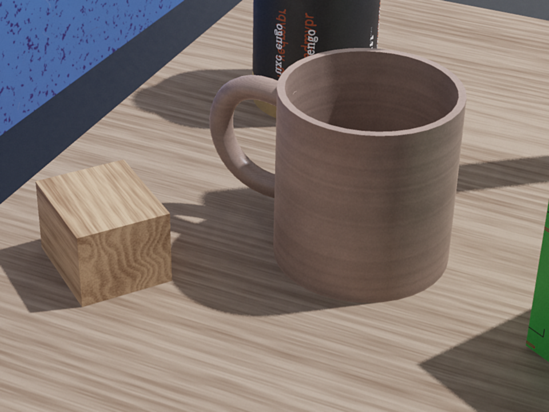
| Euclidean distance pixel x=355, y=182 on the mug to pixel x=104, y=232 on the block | 0.098 m |
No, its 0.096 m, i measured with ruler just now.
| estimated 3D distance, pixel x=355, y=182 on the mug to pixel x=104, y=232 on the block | 0.096 m |
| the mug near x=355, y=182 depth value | 0.474 m |
